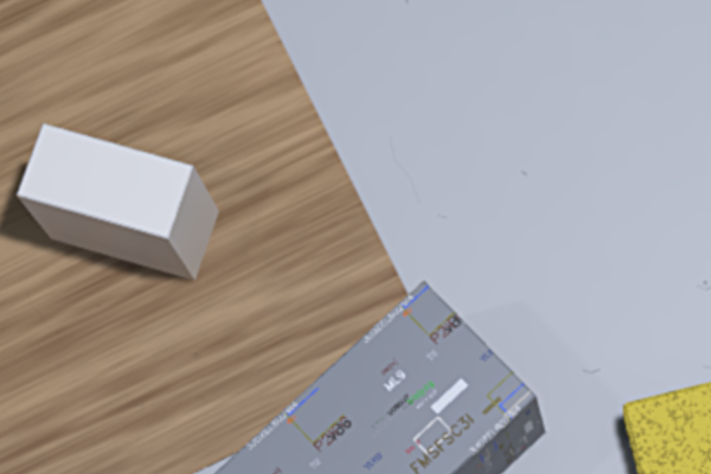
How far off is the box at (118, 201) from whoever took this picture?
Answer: 129 centimetres.
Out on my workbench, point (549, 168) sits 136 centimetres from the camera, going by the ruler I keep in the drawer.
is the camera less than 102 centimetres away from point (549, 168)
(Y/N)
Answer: N.
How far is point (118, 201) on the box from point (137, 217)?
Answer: 1 centimetre.
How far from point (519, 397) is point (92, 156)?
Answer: 22 centimetres.
